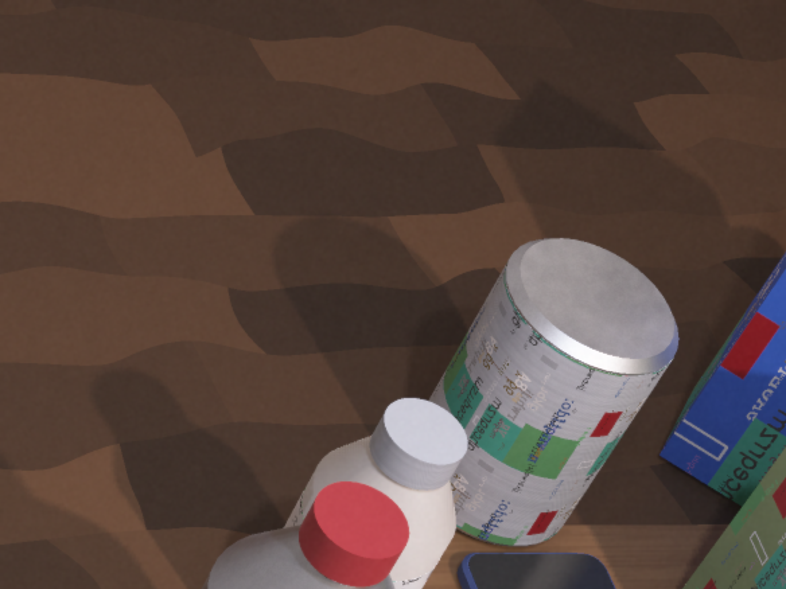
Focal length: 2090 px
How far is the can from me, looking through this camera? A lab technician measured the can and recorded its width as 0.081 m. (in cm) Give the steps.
True size = 8.1 cm (your figure)
Endpoints: (459, 348), (618, 439)
Size in pixels = √((618 − 459)² + (439 − 348)²) = 183 px
Distance from the camera = focal length × true size ÷ size in pixels = 2090 × 8.1 ÷ 183 = 92.5 cm
